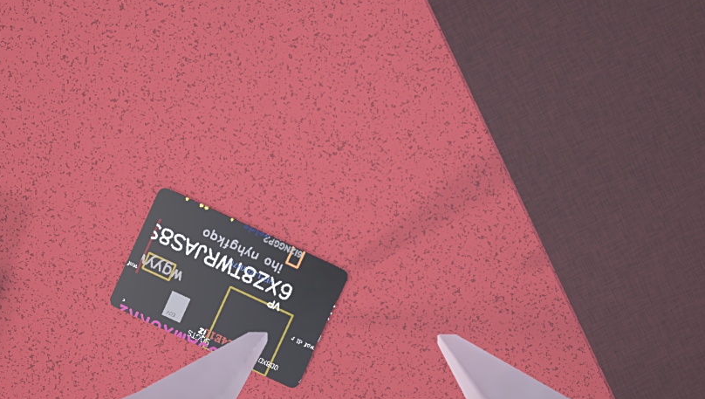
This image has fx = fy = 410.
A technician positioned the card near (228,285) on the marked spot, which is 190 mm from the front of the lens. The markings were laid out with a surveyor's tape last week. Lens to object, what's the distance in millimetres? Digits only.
190
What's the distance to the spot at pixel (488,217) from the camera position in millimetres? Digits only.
190
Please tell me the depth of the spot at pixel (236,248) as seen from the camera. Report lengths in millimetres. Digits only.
190
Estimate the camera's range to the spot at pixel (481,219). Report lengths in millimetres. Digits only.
190
